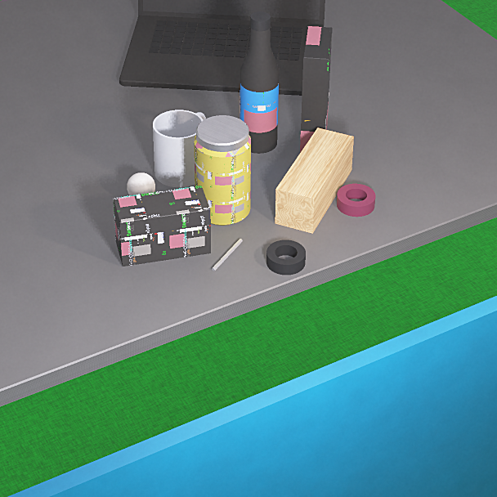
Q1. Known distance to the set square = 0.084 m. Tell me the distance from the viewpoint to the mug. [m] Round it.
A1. 2

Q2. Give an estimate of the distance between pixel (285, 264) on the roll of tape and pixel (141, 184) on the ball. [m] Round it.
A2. 0.3

